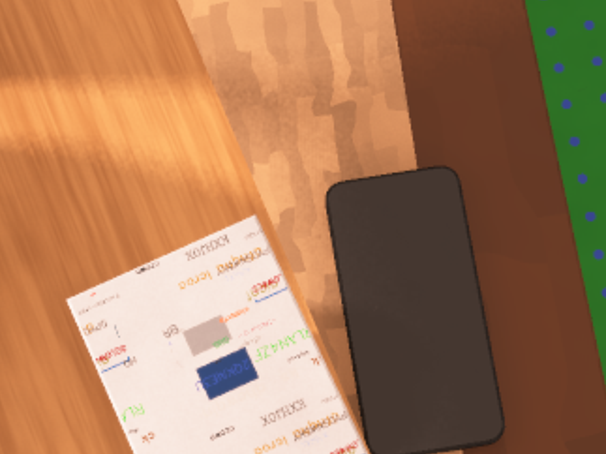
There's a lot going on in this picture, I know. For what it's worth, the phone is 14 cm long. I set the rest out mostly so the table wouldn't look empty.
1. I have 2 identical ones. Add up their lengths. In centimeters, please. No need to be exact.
28 cm
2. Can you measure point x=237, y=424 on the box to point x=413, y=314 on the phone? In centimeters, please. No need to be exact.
45 cm
